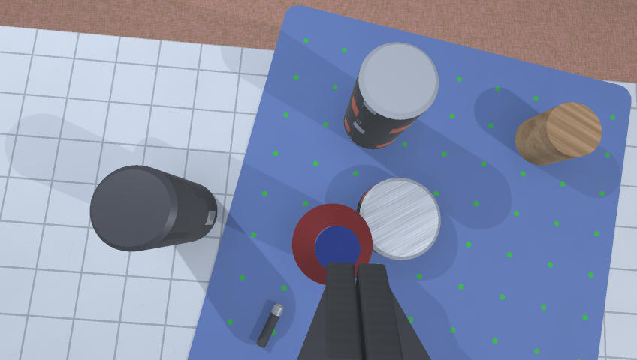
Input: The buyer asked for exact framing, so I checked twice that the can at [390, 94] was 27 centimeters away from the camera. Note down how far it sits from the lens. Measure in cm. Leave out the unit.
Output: 27
